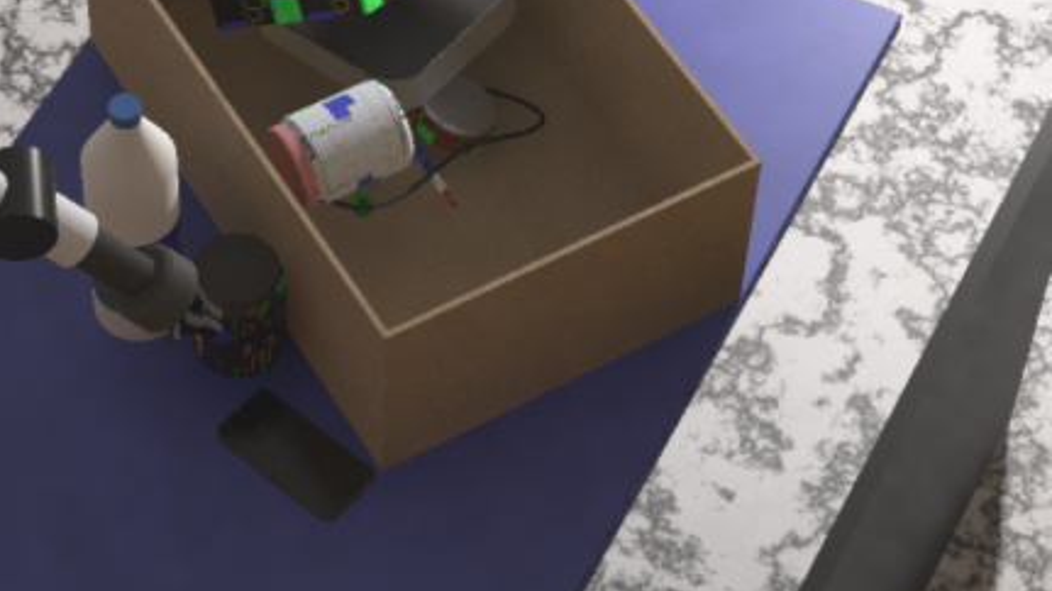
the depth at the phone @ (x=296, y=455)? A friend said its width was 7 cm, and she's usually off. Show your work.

True span ≈ 7.0 cm
Endpoints: (273, 483), (316, 426)
Apparent span = √((316 - 273)² + (483 - 426)²) = 71 px
Focal length ≈ 3630 px
Depth = focal length × true span / apparent span = 3630 × 7.0 / 71 = 357.9 cm
